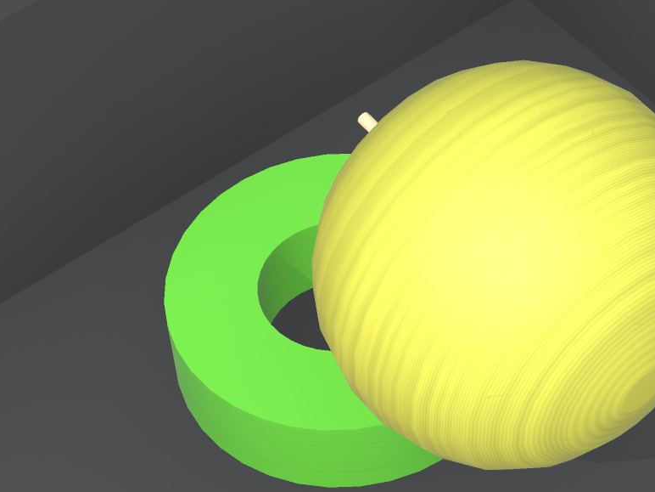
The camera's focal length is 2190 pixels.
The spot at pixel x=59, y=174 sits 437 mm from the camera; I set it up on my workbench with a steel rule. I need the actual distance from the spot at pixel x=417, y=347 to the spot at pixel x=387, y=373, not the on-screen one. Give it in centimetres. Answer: 0.9 centimetres
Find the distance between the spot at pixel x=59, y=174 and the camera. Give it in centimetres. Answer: 43.7 centimetres
